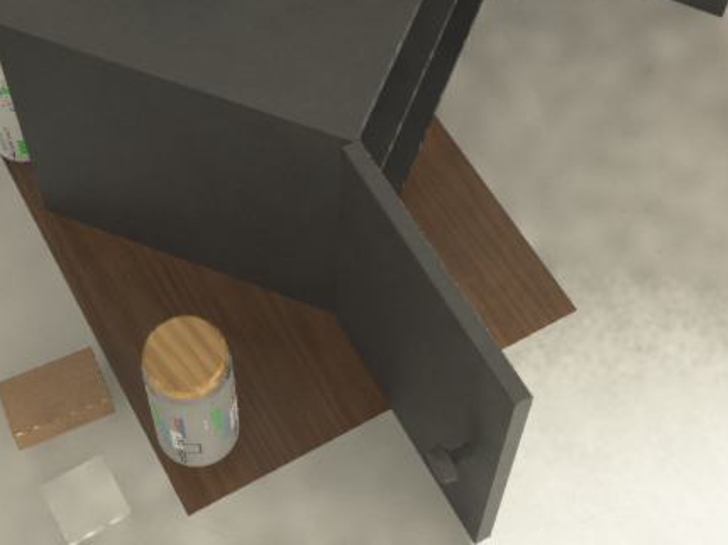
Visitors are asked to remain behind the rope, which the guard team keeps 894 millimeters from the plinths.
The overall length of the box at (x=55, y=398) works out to 80 millimeters.
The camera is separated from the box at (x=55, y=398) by 1154 millimeters.
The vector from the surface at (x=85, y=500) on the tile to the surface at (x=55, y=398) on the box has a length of 83 millimeters.
